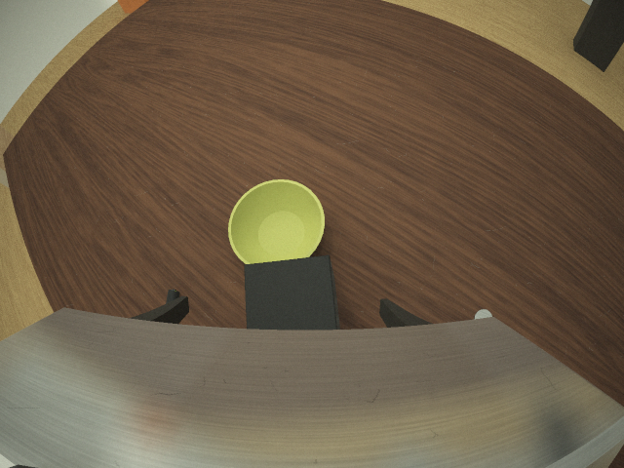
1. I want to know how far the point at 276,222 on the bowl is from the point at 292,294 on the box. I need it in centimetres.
12.8
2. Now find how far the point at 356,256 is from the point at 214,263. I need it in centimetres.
15.8
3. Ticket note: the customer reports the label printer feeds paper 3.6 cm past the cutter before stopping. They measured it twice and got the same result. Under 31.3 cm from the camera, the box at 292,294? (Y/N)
Y
